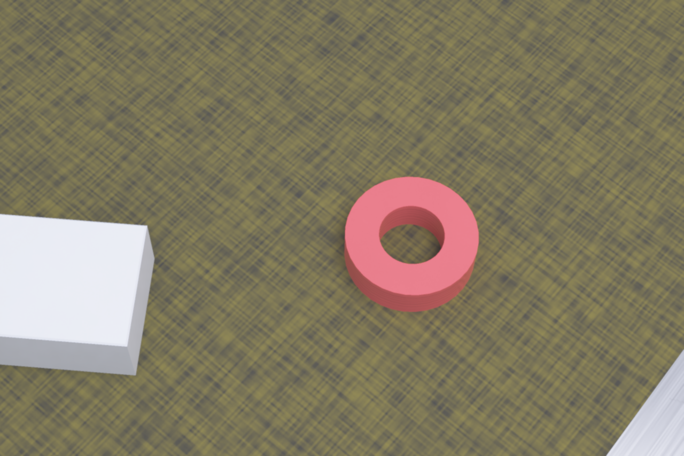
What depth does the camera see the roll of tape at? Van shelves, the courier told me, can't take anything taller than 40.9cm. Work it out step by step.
True size ≈ 6.4 cm
Edges: (345, 231), (475, 257)
Apparent size = √((475 − 345)² + (257 − 231)²) = 133 px
Focal length ≈ 1400 px
Depth = focal length × true size / apparent size = 1400 × 6.4 / 133 = 67.4 cm
